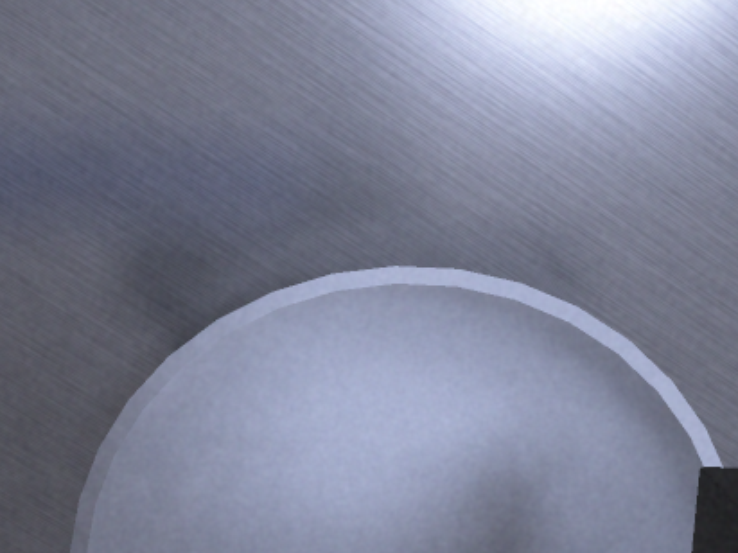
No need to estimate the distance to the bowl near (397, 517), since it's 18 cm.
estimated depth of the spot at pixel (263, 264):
17 cm
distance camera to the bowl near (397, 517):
18 cm
